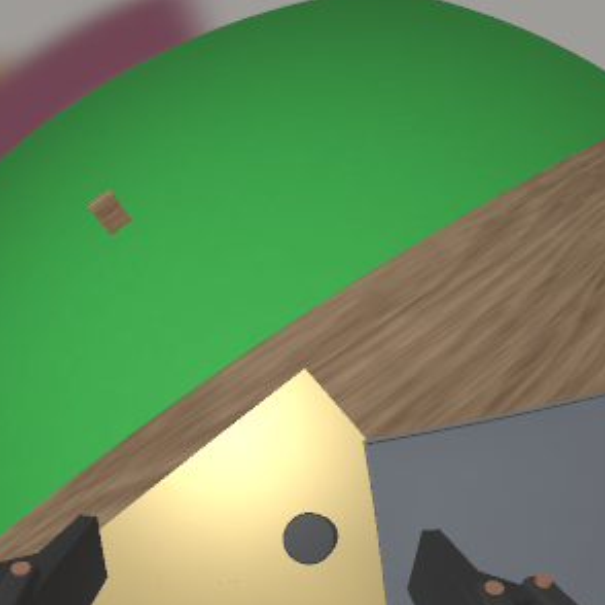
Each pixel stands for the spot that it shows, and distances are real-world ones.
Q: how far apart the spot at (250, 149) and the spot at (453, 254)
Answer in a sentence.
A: Measured point to point, the spot at (250, 149) and the spot at (453, 254) are 181.2 cm apart.
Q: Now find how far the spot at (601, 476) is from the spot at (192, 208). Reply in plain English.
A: Straight-line distance, the spot at (192, 208) to the spot at (601, 476): 178.8 cm.
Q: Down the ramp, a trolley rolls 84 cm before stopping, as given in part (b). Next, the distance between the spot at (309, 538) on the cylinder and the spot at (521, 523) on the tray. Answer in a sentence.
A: The spot at (309, 538) on the cylinder and the spot at (521, 523) on the tray are 16.5 cm apart.
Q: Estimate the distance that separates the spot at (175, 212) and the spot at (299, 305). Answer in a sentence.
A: Going straight from the spot at (175, 212) to the spot at (299, 305) covers 83.5 cm.
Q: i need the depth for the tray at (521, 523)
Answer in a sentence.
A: The range from the camera to the tray at (521, 523) is 21.9 cm.
